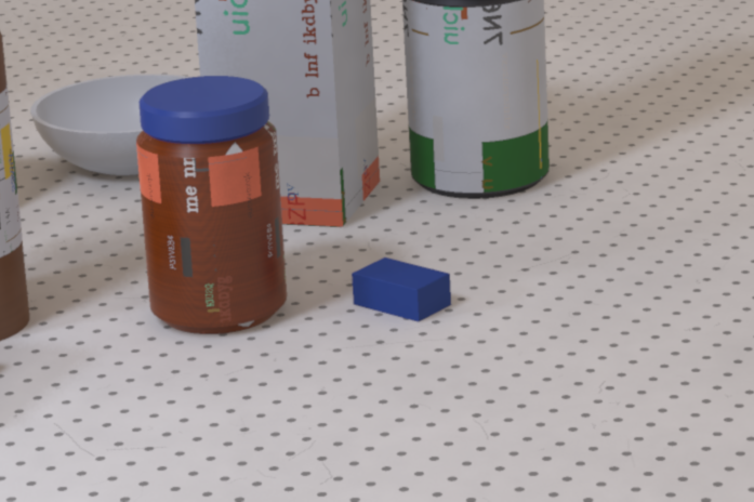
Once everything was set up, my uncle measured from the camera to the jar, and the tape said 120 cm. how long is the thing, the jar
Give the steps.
Distance ~ 120.0 cm (your figure)
Edges: (202, 76), (219, 334)
Apparent size = sqrt((219 - 202)**2 + (334 - 76)**2) = 259 px
Focal length ~ 2570 px
Actual size = distance * apparent size / focal length = 120.0 * 259 / 2570 = 12.1 cm
